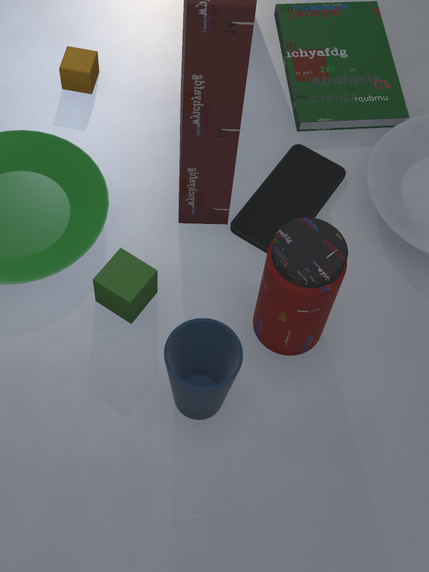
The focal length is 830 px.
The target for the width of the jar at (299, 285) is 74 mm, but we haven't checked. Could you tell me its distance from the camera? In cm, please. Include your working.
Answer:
Physical size: about 6.8 cm
Edges: (263, 272), (334, 300)
Size in the image = sqrt((334 - 263)^2 + (300 - 272)^2) = 76 px
Distance = focal length * physical size / size in the image = 830 * 6.8 / 76 = 74.3 cm
